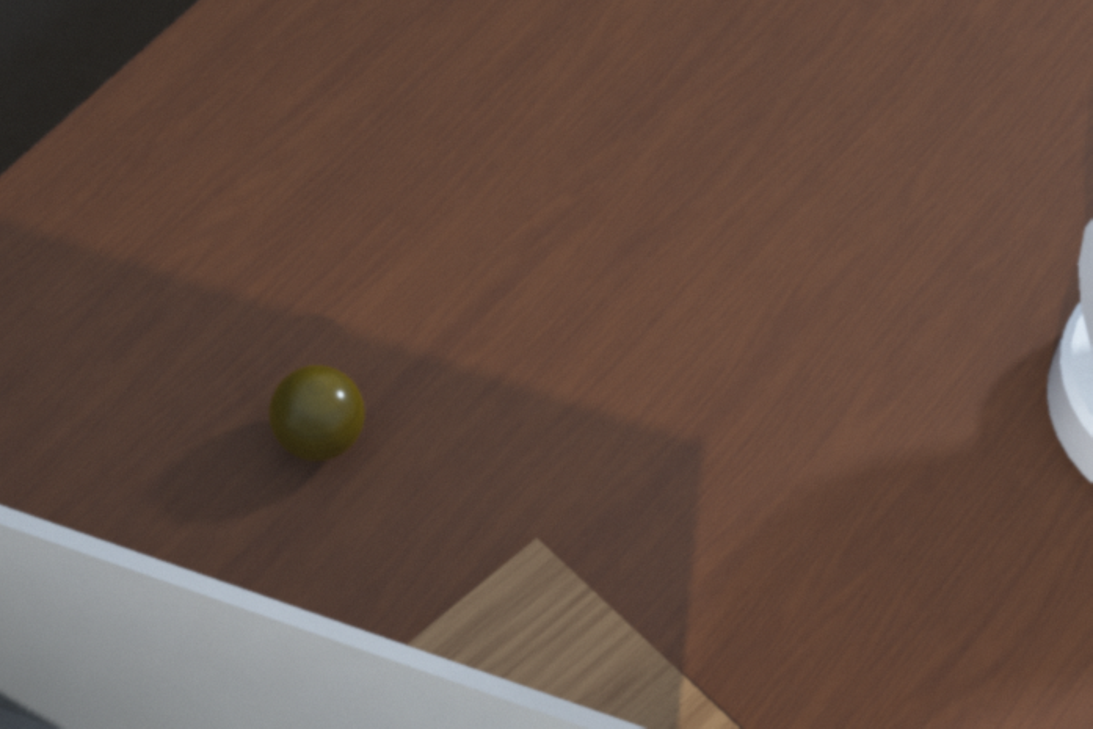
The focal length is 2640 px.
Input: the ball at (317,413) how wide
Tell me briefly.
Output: Roughly 4.1cm.
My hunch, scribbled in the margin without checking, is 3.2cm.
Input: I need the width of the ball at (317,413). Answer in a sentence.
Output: I'd estimate 4.1cm.
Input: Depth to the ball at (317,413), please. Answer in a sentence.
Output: The ball at (317,413) sits about 115.8cm away.
